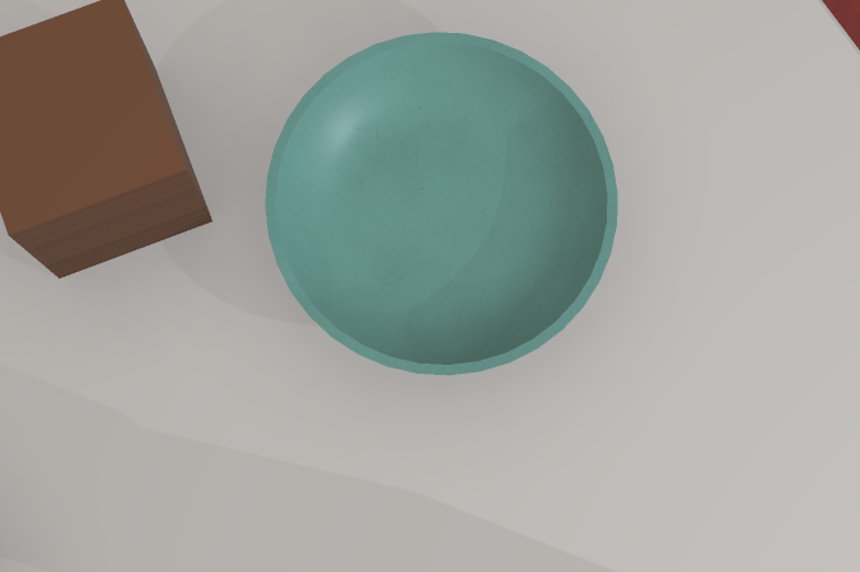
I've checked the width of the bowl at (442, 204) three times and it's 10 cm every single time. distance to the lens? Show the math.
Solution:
True size = 10.0 cm (given)
Opposite edges: (318, 80), (564, 326)
Size in pixels = sqrt((564 - 318)^2 + (326 - 80)^2) = 348 px
Focal length ≈ 1470 px
Distance from the camera = focal length * true size / size in pixels = 1470 * 10.0 / 348 = 42.2 cm
